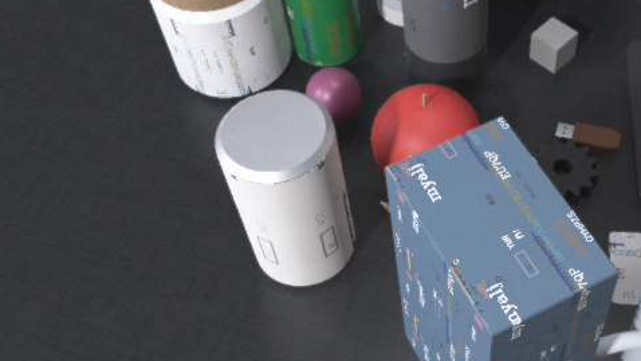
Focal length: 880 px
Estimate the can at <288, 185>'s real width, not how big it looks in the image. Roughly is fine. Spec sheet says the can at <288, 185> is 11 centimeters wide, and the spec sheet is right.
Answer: 11 centimeters
